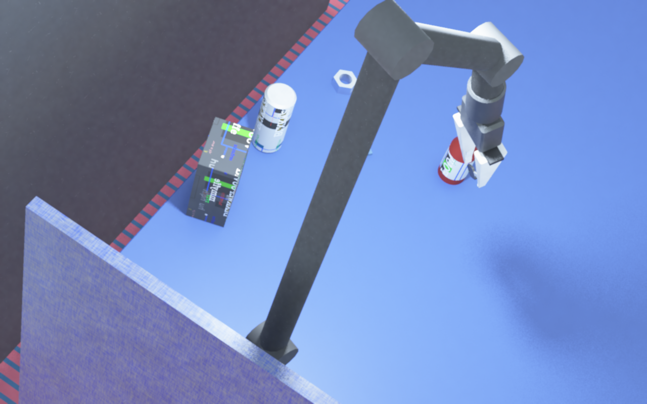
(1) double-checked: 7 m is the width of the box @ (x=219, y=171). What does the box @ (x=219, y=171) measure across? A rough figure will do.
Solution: I think there's been a mix-up: it looks like 7 cm, not 7 m.
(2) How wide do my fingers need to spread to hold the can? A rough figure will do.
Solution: 5 cm
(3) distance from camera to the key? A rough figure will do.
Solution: 177 cm
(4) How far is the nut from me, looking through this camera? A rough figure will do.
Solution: 226 cm
